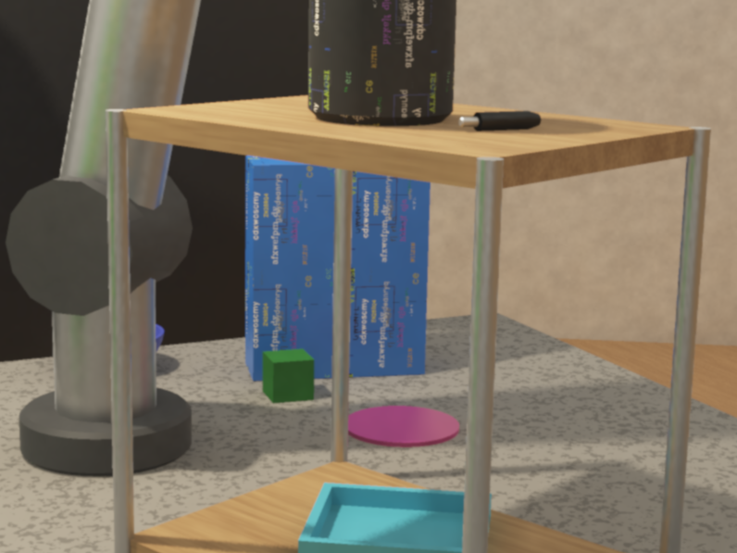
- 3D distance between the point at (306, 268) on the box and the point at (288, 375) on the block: 0.11 m
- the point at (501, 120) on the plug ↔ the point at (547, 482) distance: 0.384 m
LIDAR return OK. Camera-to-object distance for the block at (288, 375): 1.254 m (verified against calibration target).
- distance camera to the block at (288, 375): 1.254 m
